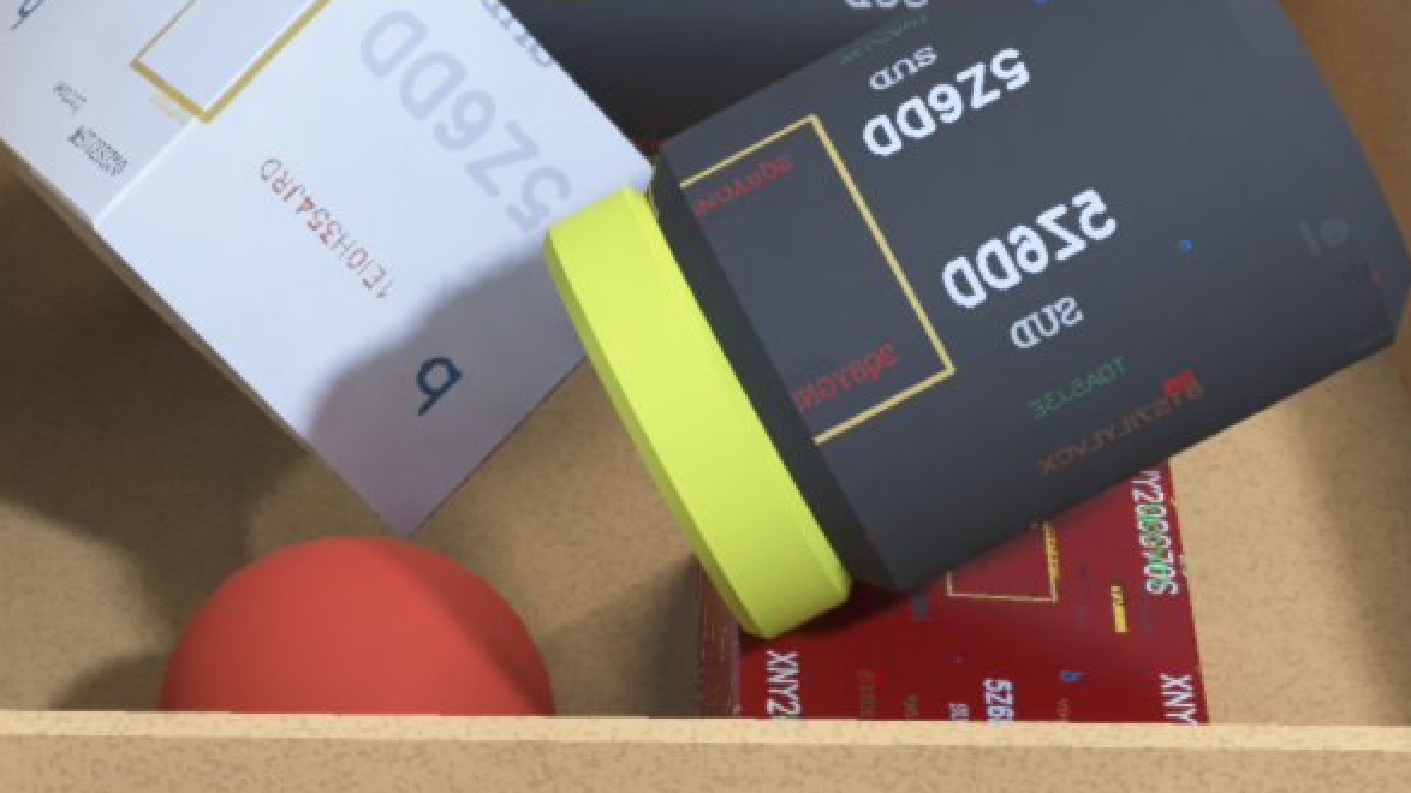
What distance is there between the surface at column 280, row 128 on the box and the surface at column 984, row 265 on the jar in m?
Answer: 0.128
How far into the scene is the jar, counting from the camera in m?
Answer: 0.57
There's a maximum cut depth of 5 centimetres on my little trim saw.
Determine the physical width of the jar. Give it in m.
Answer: 0.064
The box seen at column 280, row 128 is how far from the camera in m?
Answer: 0.668
